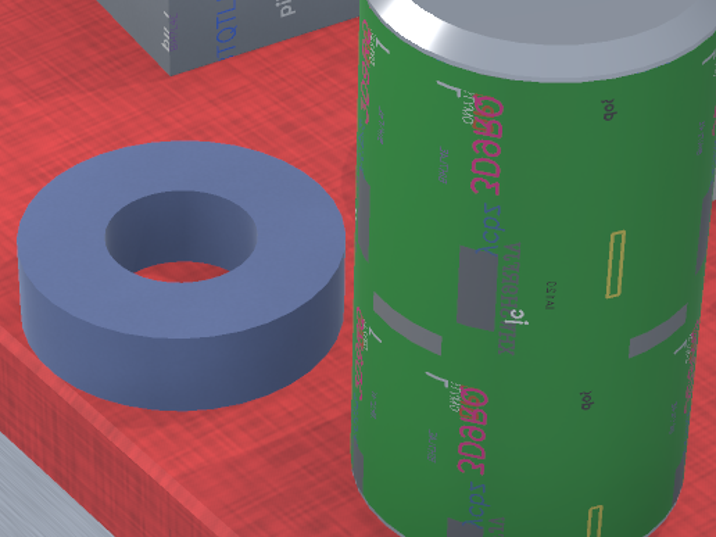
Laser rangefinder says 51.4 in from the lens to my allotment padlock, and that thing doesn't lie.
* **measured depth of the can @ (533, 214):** 23.1 in.
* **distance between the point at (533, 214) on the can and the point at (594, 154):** 0.6 in.
